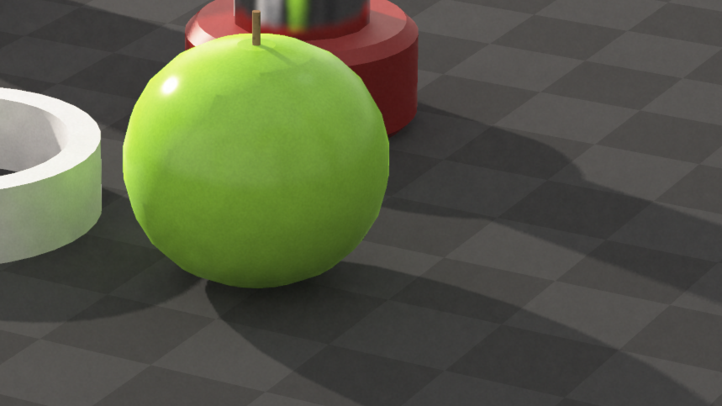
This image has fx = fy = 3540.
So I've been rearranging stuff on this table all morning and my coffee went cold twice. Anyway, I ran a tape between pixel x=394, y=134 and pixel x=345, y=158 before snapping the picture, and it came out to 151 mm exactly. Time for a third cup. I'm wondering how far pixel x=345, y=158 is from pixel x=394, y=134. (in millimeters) 151 mm.
